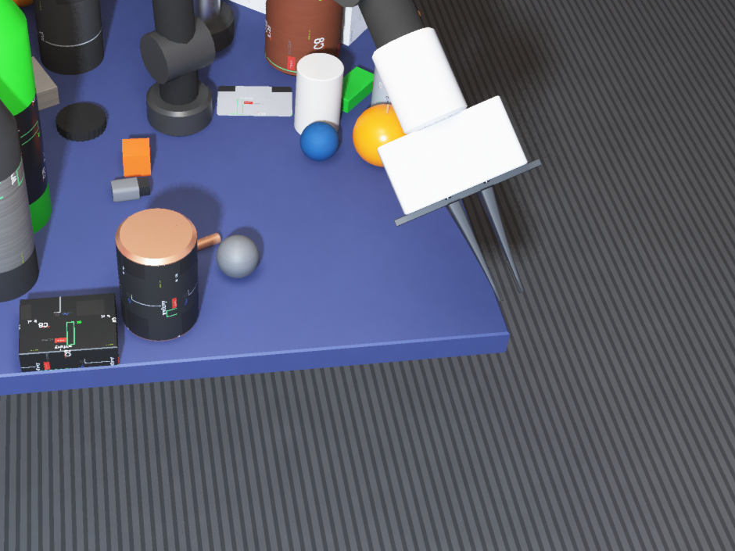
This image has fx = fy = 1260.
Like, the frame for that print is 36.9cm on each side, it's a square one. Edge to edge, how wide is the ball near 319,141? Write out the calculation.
Depth ≈ 135.0 cm
Edge pixels: (299, 141), (338, 141)
Apparent span = 338 - 299 = 39 px
Real span = depth × apparent span / focal length = 135.0 × 39 / 1260 = 4.2 cm
